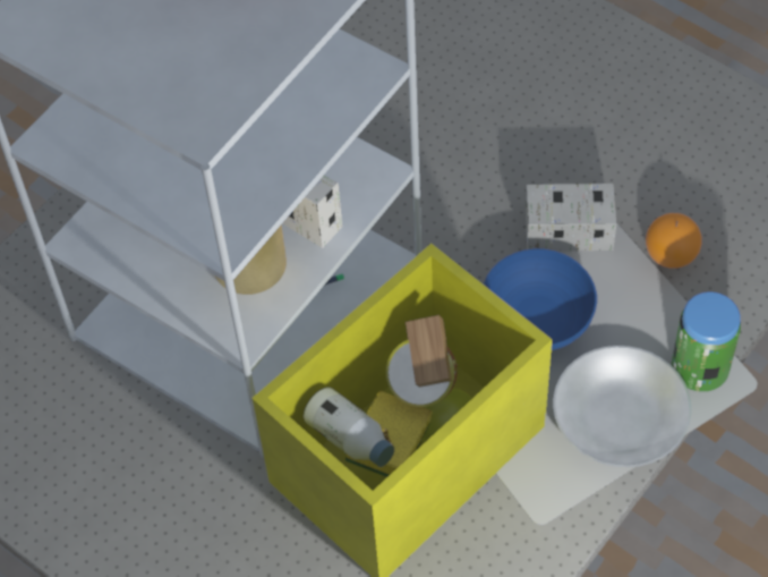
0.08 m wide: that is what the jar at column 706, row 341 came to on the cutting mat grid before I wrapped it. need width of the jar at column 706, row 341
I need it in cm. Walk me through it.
Real size = 8.0 cm (given)
No estimate is needed, so the answer is 8.0 cm.
